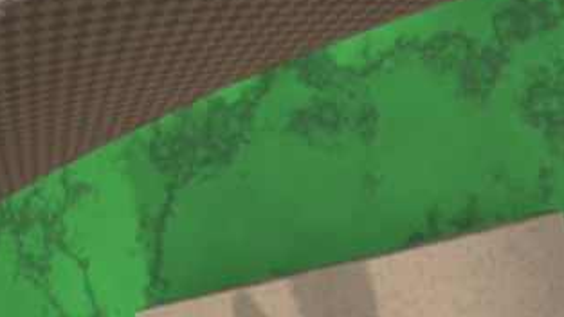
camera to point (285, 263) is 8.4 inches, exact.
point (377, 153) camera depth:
8.1 inches
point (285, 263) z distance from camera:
8.4 inches
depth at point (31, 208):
10.2 inches
